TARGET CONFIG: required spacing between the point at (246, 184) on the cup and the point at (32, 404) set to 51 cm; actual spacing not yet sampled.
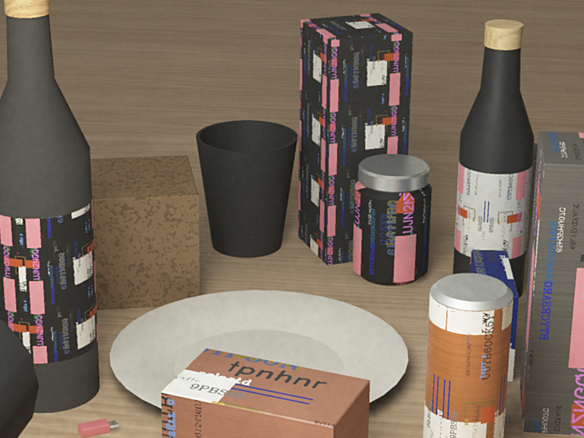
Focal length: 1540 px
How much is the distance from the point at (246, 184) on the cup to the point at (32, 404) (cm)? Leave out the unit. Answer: 57
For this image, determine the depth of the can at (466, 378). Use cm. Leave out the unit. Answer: 98
